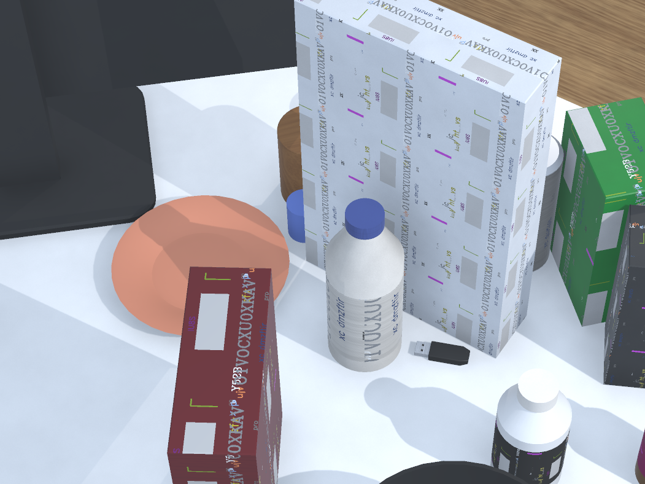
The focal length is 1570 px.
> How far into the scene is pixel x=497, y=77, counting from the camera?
107.6 cm
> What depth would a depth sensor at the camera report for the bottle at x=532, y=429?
115 cm
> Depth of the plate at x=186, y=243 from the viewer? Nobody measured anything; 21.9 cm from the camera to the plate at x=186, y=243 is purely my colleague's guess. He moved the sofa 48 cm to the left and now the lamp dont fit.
137.7 cm
